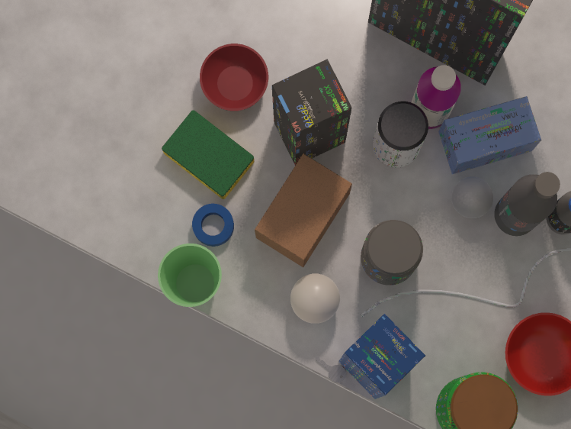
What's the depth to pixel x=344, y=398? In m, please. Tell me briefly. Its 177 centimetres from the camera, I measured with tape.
Depth: 1.77 m.
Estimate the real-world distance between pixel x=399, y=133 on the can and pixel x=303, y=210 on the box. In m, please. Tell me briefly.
Straight line: 0.12 m.
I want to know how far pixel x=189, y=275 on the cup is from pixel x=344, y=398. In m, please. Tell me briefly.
Straight line: 0.52 m.
